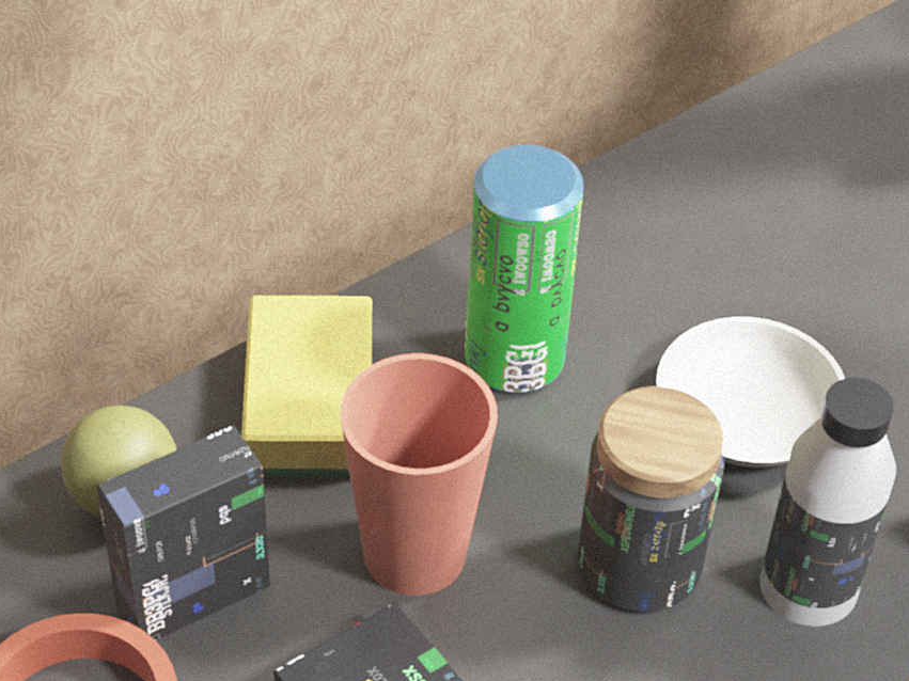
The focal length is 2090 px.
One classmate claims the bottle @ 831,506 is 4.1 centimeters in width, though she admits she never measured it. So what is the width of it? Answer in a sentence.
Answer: My estimate is 4.6 centimeters.
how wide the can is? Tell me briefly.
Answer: About 5.2 centimeters across.
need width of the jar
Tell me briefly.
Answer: Something like 6 centimeters.
